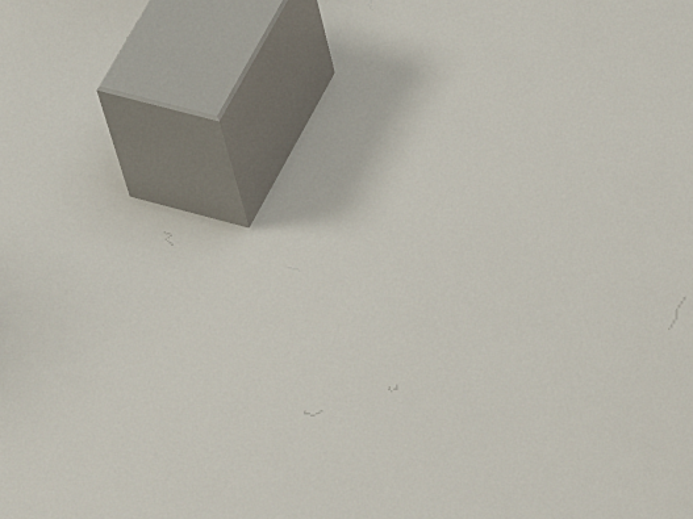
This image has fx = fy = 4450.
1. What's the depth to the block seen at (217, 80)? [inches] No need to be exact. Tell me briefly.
Looks like 37 in.
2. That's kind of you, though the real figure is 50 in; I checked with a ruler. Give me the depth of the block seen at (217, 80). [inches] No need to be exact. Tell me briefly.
According to the information above, 50 in.
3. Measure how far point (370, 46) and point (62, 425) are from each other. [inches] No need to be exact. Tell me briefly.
6 in
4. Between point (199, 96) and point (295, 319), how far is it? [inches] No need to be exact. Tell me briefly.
3 in
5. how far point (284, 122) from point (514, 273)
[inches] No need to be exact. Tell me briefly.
3 in
